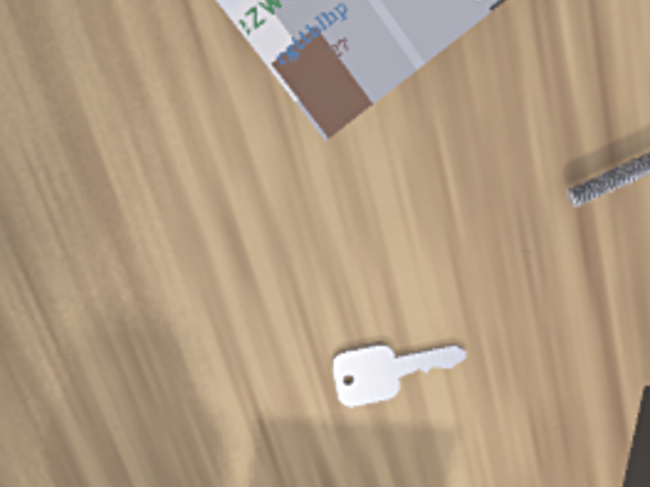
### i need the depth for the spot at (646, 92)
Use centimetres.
Its depth is about 24.6 centimetres.

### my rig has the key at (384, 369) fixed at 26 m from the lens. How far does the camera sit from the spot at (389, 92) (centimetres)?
Depth: 23.7 centimetres.

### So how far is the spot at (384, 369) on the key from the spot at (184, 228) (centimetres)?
About 7.5 centimetres apart.

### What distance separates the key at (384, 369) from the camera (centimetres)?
I think there's been a mix-up: it looks like 26.2 centimetres, not 26 m.

